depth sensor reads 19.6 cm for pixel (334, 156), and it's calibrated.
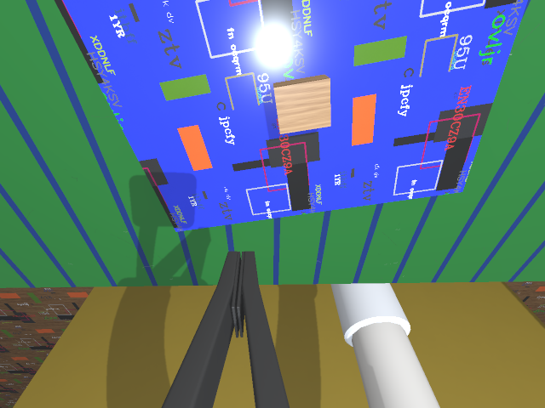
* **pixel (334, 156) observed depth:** 19.6 cm.
